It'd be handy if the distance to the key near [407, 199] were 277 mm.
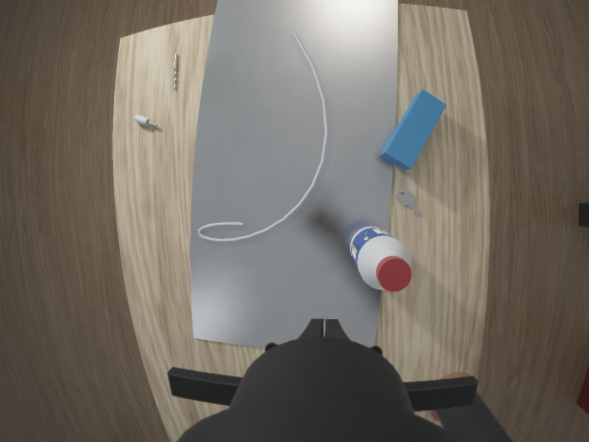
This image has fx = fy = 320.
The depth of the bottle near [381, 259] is 276 mm.
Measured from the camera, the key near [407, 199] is 386 mm away.
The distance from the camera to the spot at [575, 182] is 991 mm.
